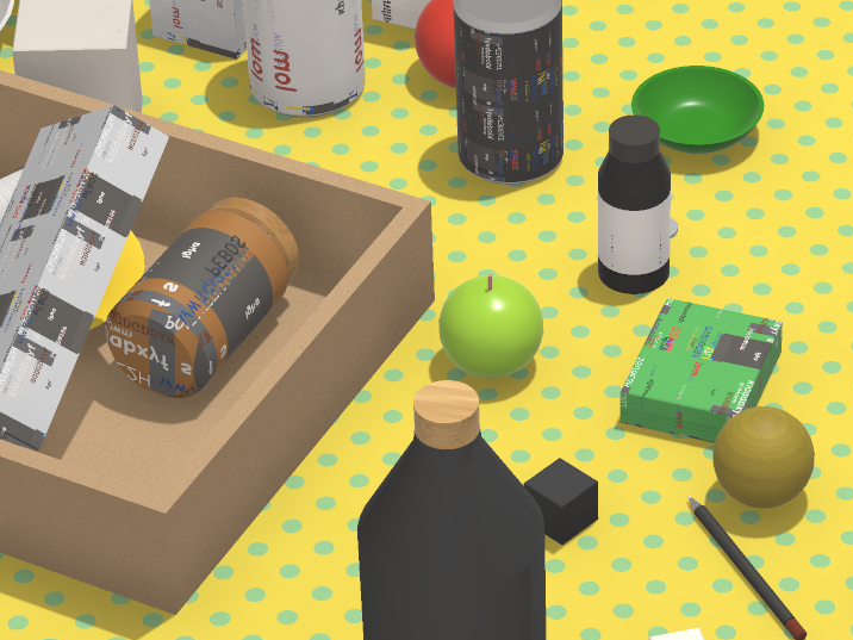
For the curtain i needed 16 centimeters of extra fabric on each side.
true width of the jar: 7 centimeters
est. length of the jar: 13 centimeters
